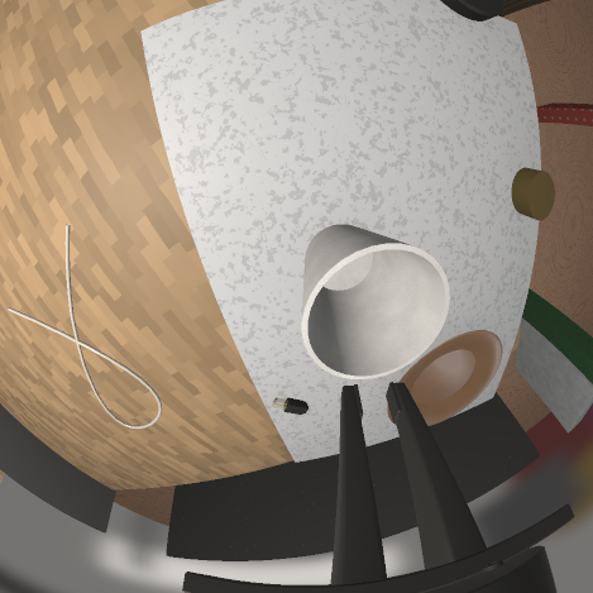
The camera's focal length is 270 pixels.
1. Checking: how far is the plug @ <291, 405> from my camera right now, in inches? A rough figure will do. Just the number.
11
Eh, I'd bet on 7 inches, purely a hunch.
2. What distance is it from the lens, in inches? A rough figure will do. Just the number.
11
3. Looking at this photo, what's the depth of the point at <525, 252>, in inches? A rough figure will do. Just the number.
9
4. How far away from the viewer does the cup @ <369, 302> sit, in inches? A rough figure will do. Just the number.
8
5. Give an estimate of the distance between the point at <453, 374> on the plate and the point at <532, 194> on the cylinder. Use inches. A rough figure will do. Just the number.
10
